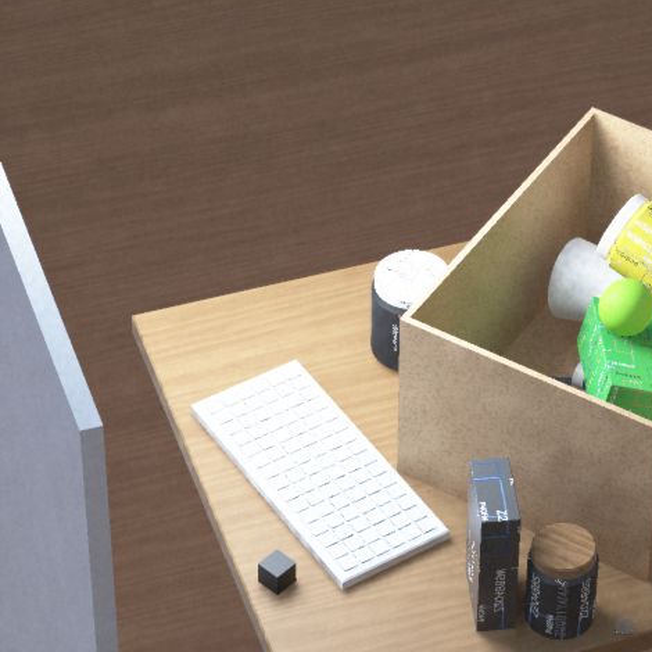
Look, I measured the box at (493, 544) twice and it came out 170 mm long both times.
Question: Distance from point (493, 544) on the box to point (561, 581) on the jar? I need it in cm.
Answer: I get 8 cm.

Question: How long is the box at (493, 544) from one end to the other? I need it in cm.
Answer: 17 cm end to end.

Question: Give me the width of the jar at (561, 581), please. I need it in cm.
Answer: 6 cm wide.

